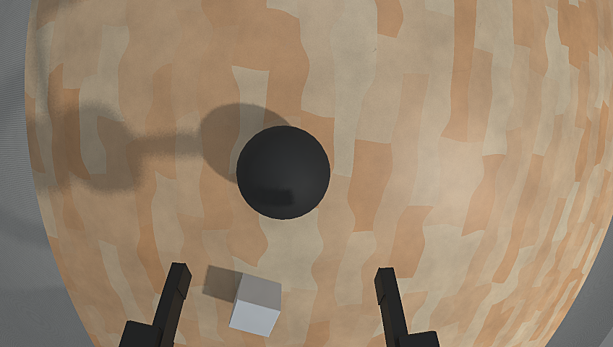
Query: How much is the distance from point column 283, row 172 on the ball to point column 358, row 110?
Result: 3.7 inches
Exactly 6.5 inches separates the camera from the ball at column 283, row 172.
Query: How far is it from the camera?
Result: 6.5 inches
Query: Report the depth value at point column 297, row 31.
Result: 7.9 inches
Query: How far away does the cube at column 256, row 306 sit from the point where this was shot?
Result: 8.9 inches
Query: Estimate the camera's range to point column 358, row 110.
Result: 8.7 inches
